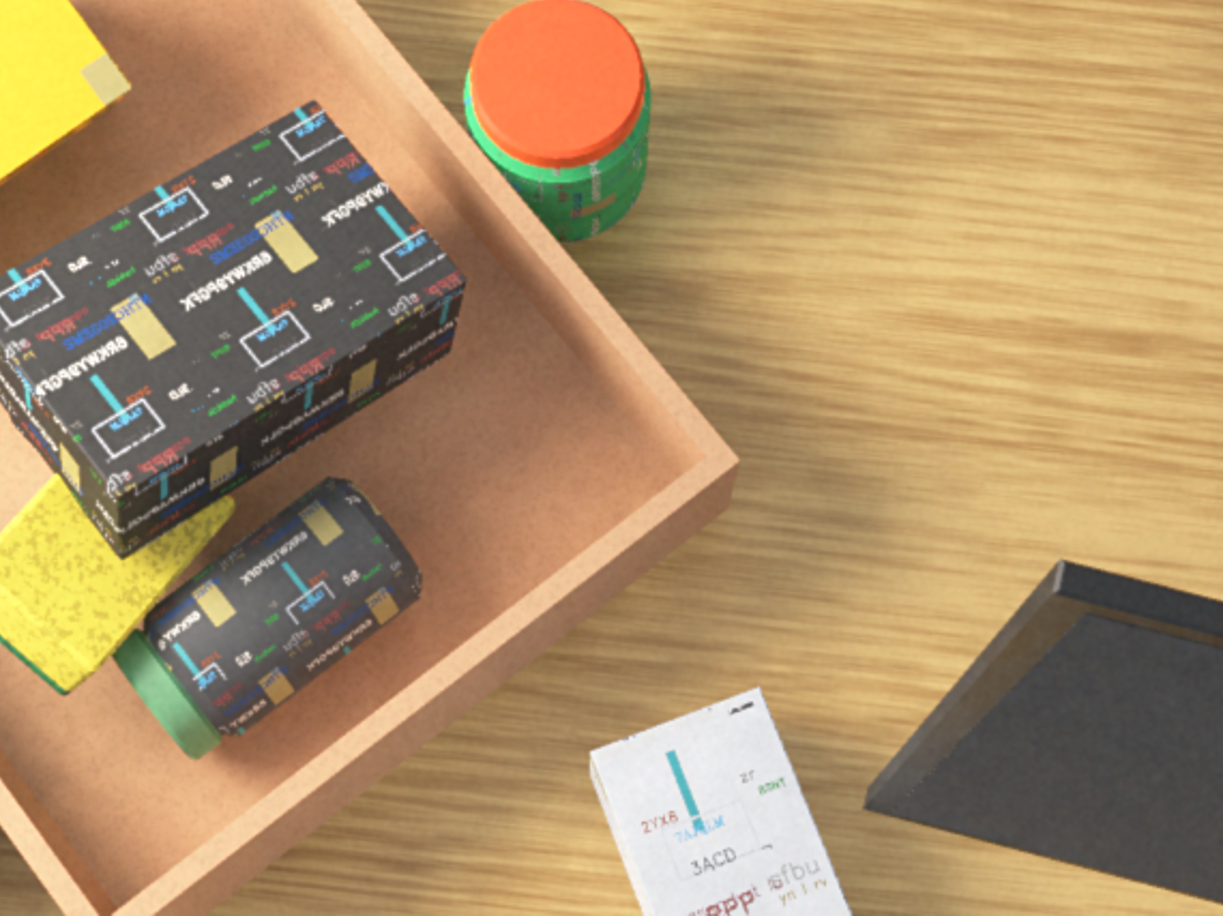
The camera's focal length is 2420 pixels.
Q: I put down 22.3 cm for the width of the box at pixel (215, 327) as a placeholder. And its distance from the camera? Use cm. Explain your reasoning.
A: True size: about 11.2 cm
Edge pixels: (140, 198), (299, 448)
Apparent size = sqrt((299 - 140)^2 + (448 - 198)^2) = 296 px
Depth = focal length * true size / apparent size = 2420 * 11.2 / 296 = 91.6 cm
